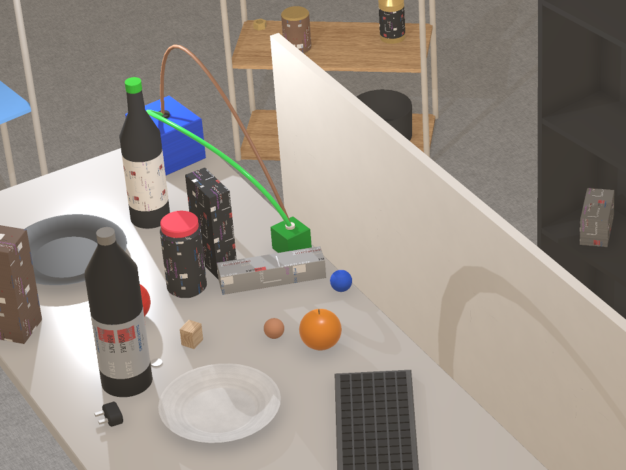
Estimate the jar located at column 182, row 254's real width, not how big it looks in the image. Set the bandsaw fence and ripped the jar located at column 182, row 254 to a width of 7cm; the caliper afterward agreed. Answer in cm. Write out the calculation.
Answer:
True size ≈ 7.0 cm (as stated)
Answer: 7.0 cm
